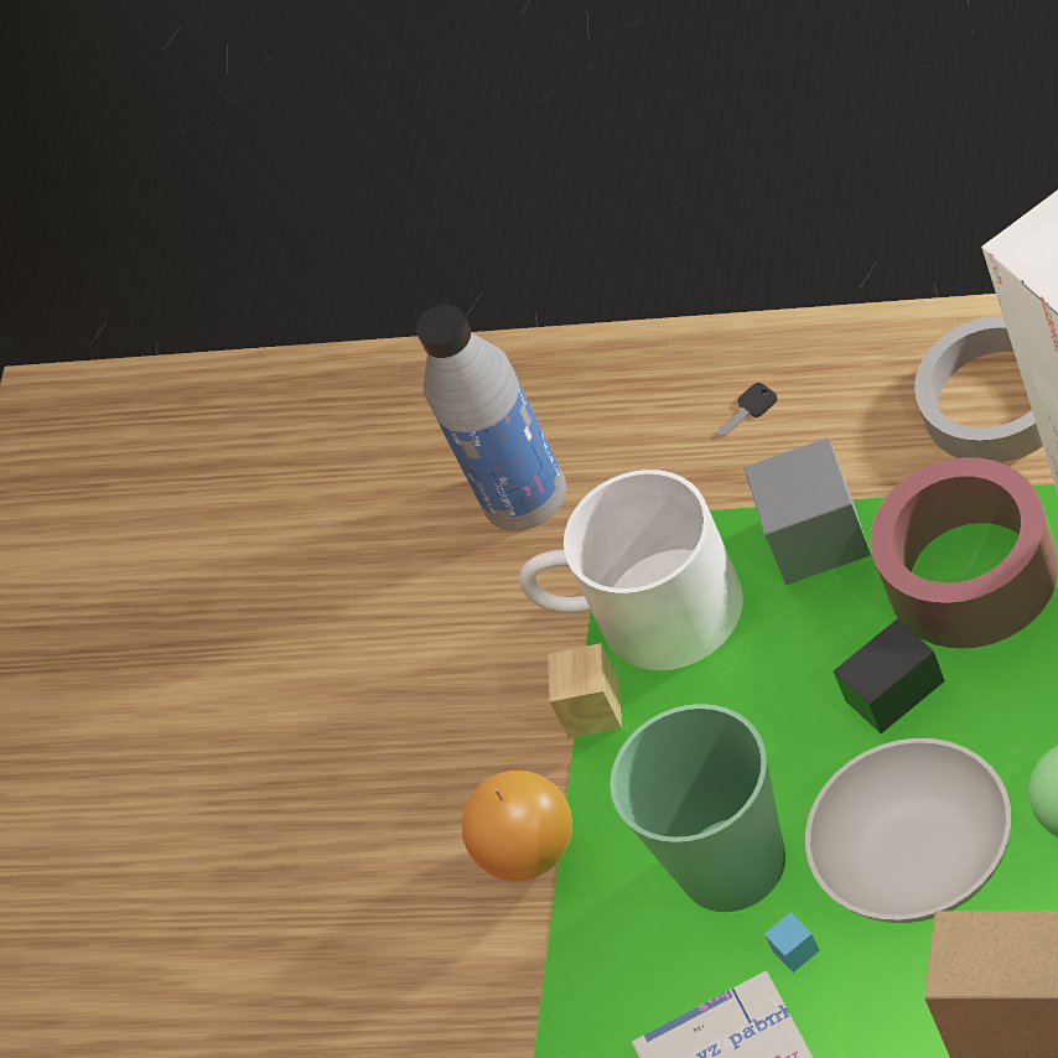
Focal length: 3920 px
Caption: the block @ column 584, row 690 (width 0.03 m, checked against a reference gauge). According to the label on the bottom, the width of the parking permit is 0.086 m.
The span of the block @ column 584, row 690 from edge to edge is 0.03 m.
